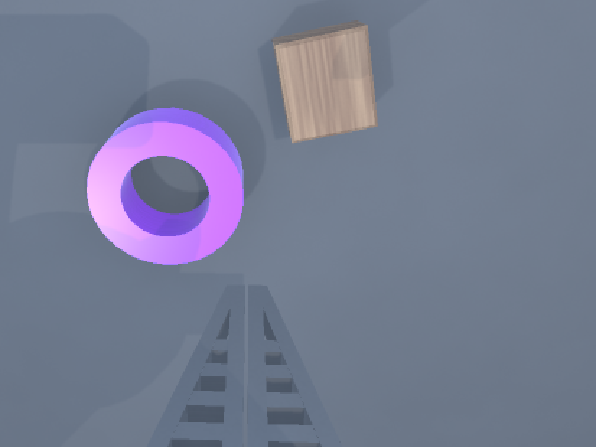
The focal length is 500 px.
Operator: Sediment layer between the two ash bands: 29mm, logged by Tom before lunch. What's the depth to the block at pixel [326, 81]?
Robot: ~161mm
